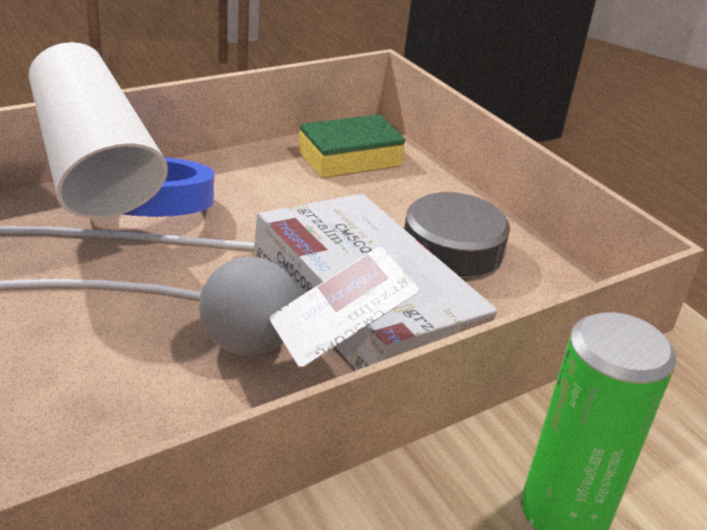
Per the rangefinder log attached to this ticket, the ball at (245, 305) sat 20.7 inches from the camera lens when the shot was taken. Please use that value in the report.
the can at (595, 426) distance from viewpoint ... 16.3 inches
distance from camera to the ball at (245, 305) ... 20.7 inches
